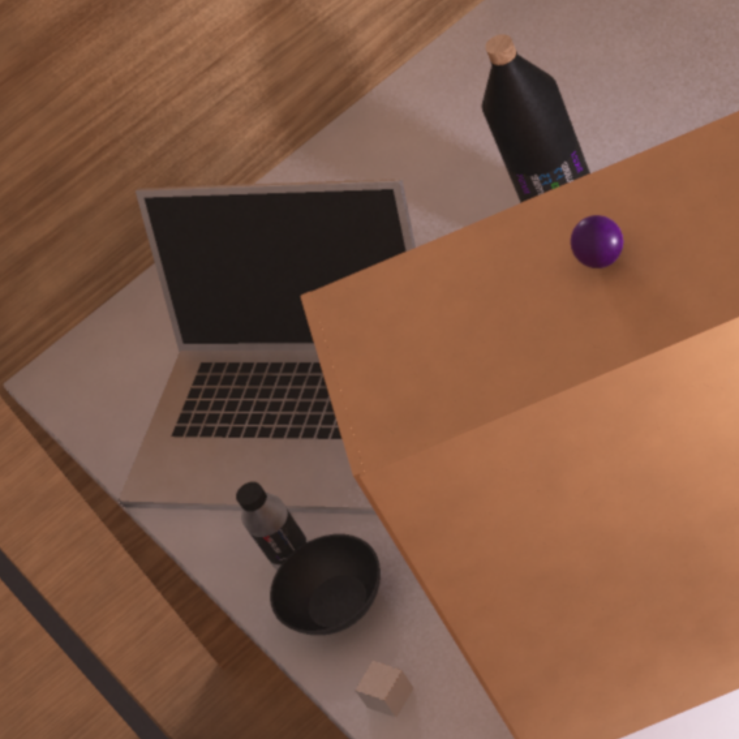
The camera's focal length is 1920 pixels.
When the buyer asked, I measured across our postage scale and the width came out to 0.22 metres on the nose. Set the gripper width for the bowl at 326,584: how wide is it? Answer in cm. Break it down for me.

Depth ≈ 205.2 cm
Opposite edges: (271, 585), (378, 585)
Span in the image = 378 − 271 = 107 px
True span = depth × span in the image / focal length = 205.2 × 107 / 1920 = 11.4 cm
